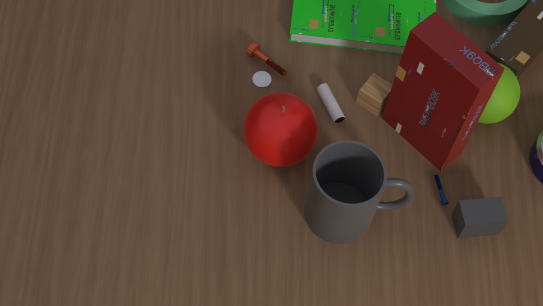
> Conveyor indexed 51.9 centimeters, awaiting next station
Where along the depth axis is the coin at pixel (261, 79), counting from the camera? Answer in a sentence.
In camera coordinates, the coin at pixel (261, 79) has a depth of 108.1 centimeters.
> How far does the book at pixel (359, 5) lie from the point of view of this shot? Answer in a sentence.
Relative to the camera, the book at pixel (359, 5) sits at a depth of 112.5 centimeters.
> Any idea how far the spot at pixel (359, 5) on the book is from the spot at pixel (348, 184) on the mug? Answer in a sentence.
The distance from the spot at pixel (359, 5) on the book to the spot at pixel (348, 184) on the mug is 24.7 centimeters.
